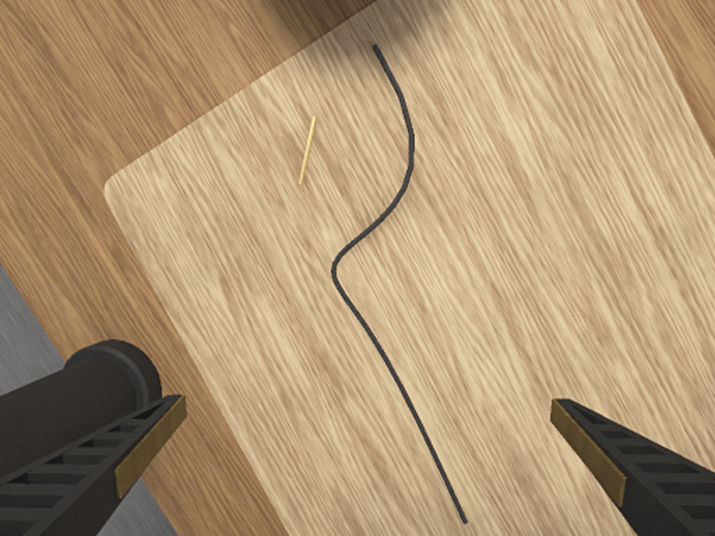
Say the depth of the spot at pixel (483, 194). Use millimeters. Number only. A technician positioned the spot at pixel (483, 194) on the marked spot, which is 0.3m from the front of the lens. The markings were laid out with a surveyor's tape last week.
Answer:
300
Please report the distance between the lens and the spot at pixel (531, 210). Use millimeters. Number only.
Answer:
296
